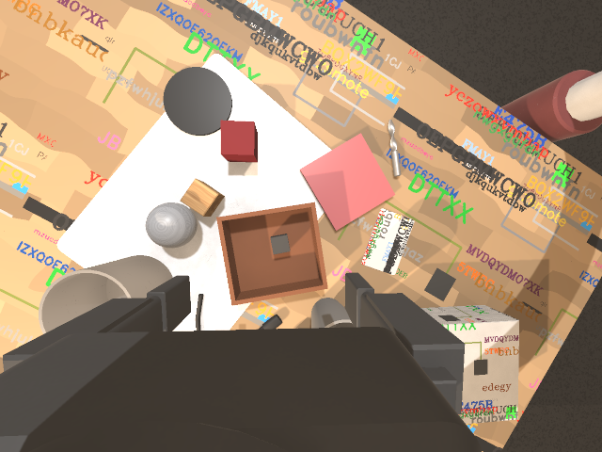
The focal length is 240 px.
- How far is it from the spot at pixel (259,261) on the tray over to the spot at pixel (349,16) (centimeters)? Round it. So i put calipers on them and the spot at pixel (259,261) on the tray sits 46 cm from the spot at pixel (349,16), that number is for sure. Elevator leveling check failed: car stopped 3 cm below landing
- 46 cm
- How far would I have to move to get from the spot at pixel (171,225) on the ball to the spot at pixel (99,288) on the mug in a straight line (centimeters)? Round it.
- 18 cm
